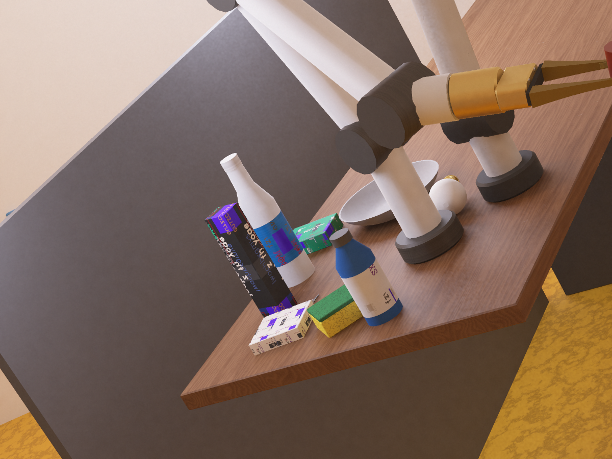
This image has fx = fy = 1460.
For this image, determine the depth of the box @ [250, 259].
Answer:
About 222 cm
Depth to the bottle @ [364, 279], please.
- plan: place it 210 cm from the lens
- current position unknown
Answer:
About 201 cm
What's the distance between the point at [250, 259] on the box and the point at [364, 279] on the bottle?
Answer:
About 27 cm
